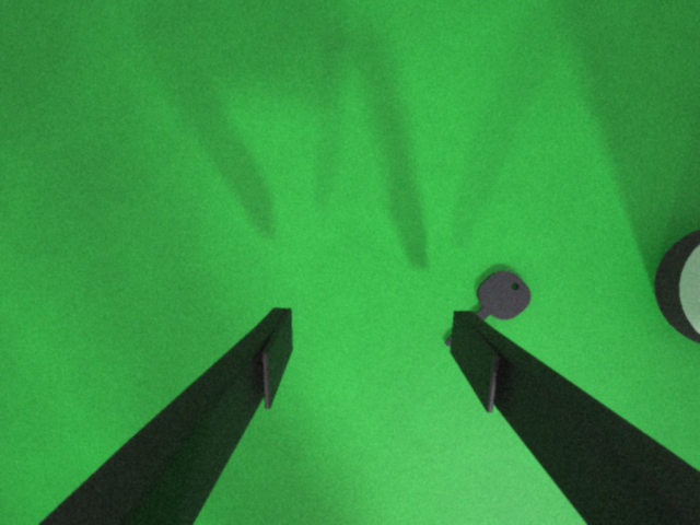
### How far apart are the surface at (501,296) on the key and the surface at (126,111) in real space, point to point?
28 centimetres.

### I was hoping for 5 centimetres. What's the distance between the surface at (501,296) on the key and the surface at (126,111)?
28 centimetres.

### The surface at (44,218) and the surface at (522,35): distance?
35 centimetres.

